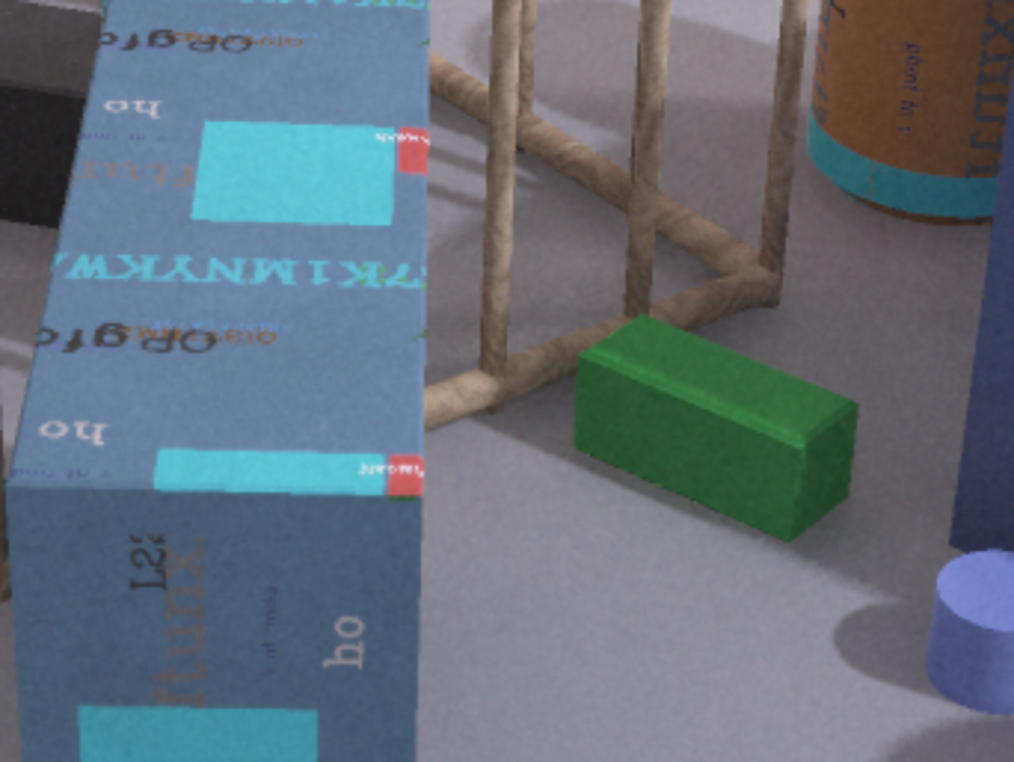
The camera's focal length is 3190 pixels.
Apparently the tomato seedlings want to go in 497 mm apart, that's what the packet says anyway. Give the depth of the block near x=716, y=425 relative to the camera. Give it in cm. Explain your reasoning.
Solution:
Actual size ≈ 3.6 cm
Endpoints: (684, 496), (741, 356)
Size in pixels = √((741 − 684)² + (496 − 356)²) = 151 px
Depth = focal length × actual size ÷ size in pixels = 3190 × 3.6 ÷ 151 = 76.1 cm
